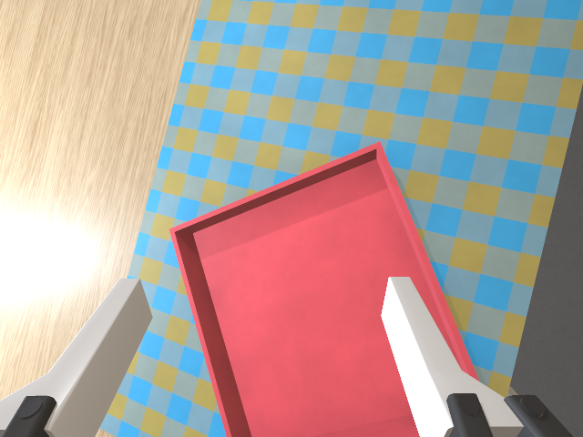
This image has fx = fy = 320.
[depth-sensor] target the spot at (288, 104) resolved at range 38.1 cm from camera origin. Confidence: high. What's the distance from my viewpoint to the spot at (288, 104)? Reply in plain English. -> The spot at (288, 104) sits 38.1 cm from the camera.
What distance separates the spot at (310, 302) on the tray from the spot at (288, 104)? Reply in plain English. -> Measured in 3D, the distance from the spot at (310, 302) on the tray to the spot at (288, 104) is 23.4 cm.
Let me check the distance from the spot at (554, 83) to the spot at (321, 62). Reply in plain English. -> The segment joining the spot at (554, 83) and the spot at (321, 62) has a length of 23.8 cm.
